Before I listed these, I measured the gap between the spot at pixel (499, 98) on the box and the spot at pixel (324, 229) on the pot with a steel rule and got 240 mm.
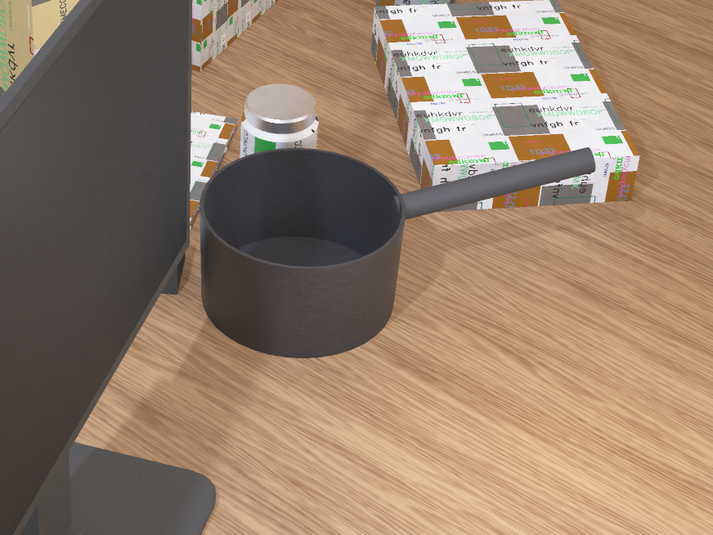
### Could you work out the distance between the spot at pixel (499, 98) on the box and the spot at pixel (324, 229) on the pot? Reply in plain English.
The distance from the spot at pixel (499, 98) on the box to the spot at pixel (324, 229) on the pot is 240 mm.

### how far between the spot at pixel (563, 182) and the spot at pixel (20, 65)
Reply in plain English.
In the real scene, the spot at pixel (563, 182) and the spot at pixel (20, 65) are separated by 507 mm, point to point.

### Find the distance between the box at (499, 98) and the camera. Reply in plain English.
The camera sees the box at (499, 98) at a depth of 1766 mm.

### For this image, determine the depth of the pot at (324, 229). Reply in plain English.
The range from the camera to the pot at (324, 229) is 1645 mm.

